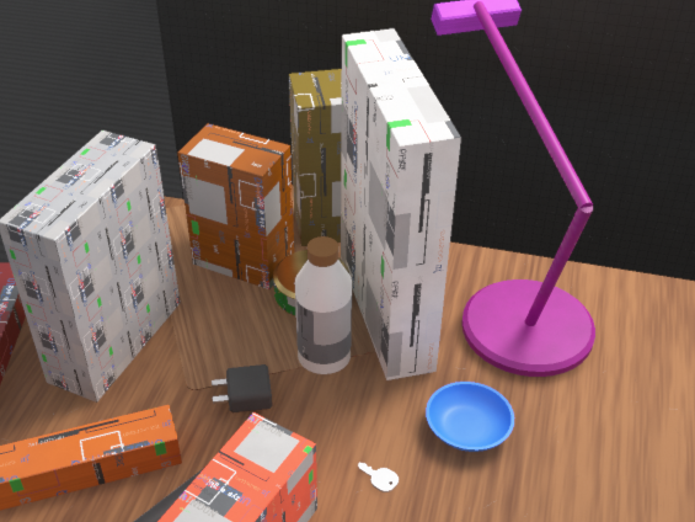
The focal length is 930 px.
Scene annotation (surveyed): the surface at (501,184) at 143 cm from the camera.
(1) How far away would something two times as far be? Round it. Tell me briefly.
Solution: Going by the figure you gave, it's 286 cm.
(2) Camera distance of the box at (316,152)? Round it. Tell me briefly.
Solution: It's 101 cm away.
